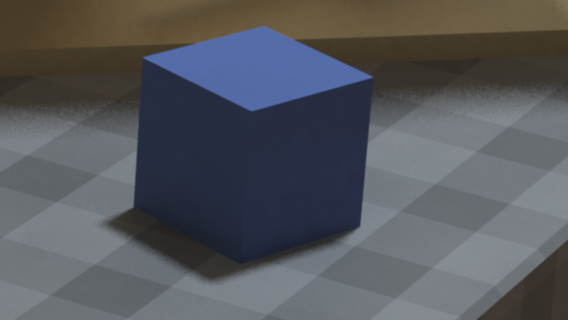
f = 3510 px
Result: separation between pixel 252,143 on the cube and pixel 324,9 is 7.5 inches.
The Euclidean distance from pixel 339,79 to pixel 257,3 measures 6.6 inches.
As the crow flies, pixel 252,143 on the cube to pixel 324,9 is 7.5 inches.
